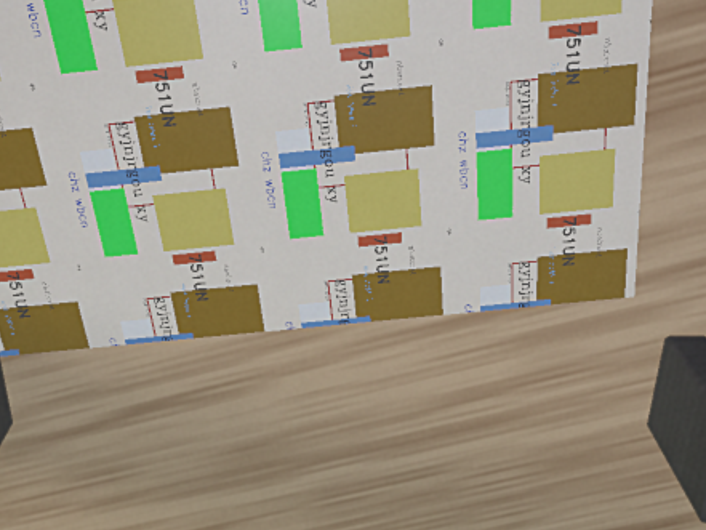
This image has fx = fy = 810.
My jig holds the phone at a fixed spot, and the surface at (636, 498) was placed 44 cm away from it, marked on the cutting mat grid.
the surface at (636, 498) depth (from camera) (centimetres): 44
